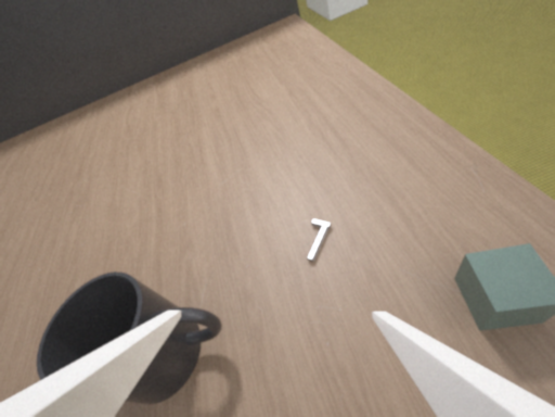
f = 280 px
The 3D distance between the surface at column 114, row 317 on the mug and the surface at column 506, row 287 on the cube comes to 29.1 cm.
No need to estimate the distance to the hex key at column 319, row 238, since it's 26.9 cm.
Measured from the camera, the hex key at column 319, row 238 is 26.9 cm away.
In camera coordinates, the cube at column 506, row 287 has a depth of 17.3 cm.
